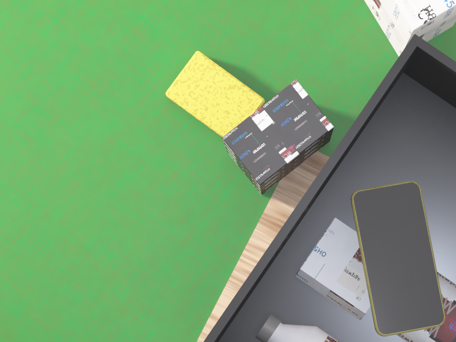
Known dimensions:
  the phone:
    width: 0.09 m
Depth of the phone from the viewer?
2.43 m
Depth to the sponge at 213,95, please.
2.52 m
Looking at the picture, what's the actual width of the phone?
0.09 m
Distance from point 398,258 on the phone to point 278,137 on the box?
0.23 m
